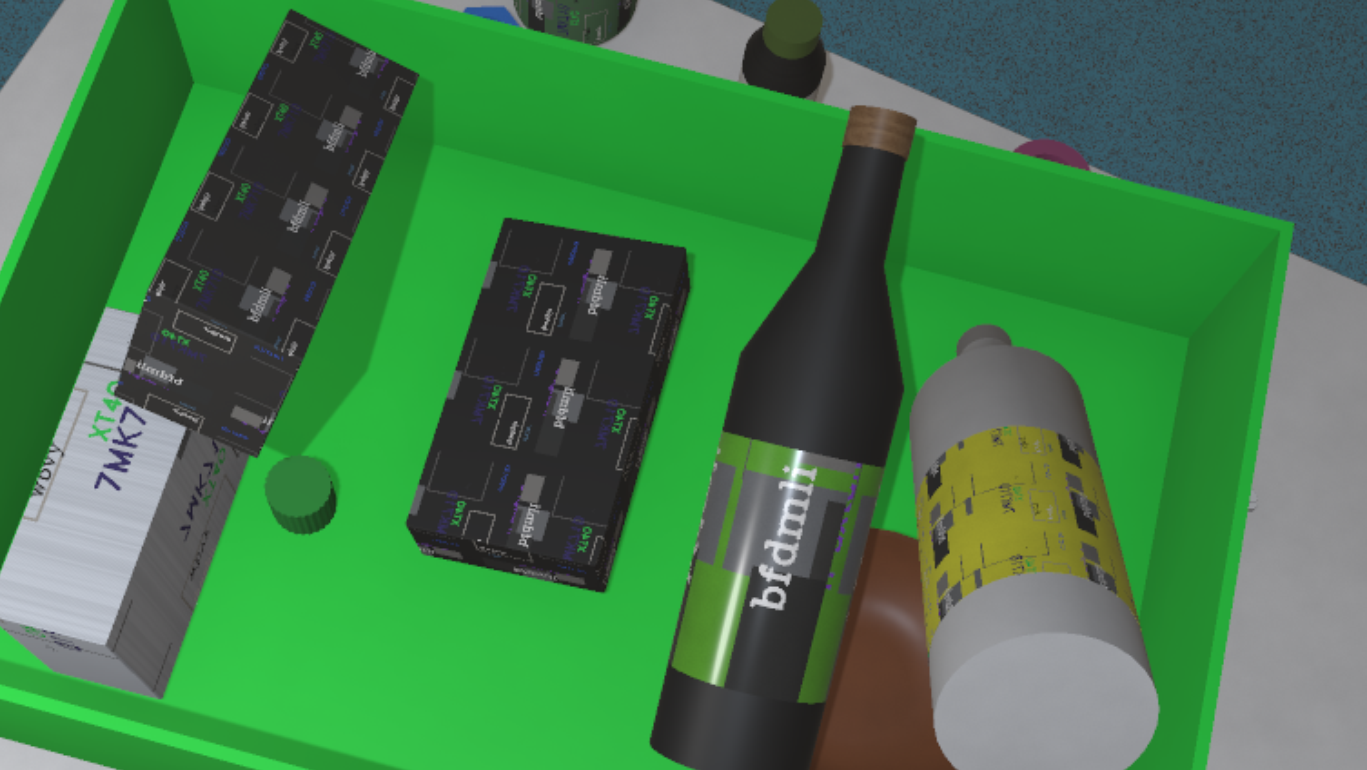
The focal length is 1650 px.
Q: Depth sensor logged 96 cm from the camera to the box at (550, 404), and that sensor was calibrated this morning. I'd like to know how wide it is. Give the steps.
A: Distance from the camera ≈ 96.0 cm (as stated)
Edge pixels: (455, 373), (651, 428)
Apparent size = √((651 - 455)² + (428 - 373)²) = 204 px
True size = distance from the camera × apparent size / focal length = 96.0 × 204 / 1650 = 11.9 cm
